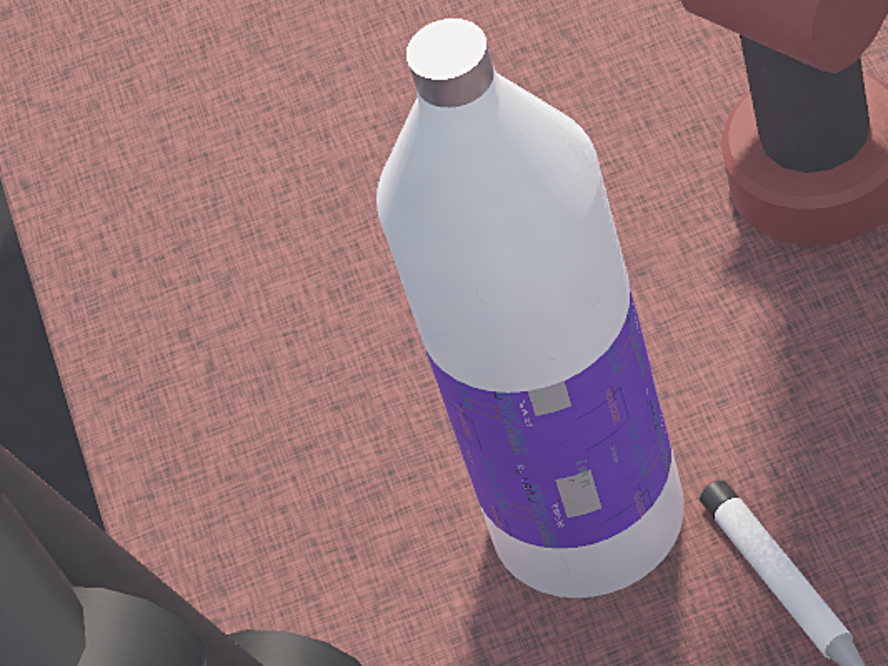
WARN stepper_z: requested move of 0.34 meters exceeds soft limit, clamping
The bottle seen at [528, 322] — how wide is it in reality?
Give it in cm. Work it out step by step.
Depth ≈ 120.2 cm
Opposite edges: (424, 341), (625, 271)
Apparent size = √((625 − 424)² + (341 − 271)²) = 213 px
Focal length ≈ 3010 px
Actual size = depth × apparent size ÷ focal length = 120.2 × 213 ÷ 3010 = 8.5 cm
